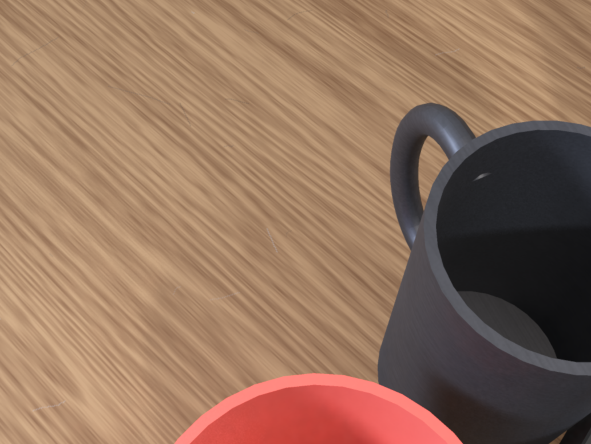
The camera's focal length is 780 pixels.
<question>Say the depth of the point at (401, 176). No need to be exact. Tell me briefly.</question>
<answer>Measured from the camera, the point at (401, 176) is 27 centimeters away.</answer>
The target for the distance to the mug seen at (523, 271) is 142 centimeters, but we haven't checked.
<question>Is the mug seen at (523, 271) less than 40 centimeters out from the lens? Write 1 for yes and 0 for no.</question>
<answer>1</answer>
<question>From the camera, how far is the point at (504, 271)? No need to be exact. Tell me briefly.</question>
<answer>In camera coordinates, the point at (504, 271) has a depth of 28 centimeters.</answer>
